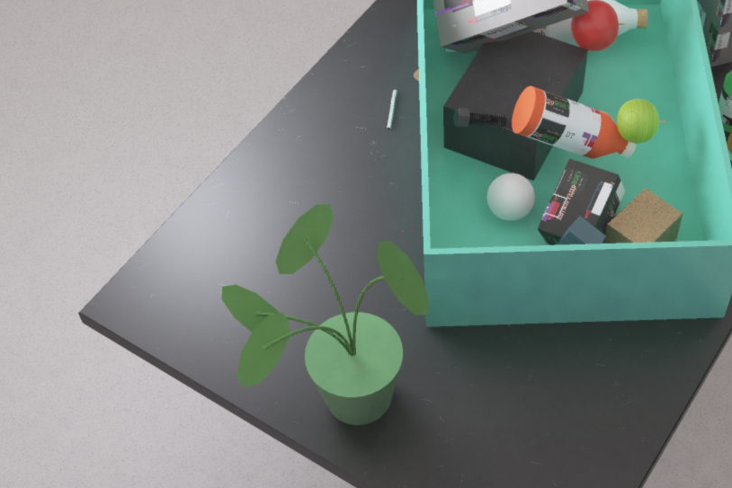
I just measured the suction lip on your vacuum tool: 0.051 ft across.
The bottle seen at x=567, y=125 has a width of 0.2 ft.
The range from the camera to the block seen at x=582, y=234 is 5.4 ft.
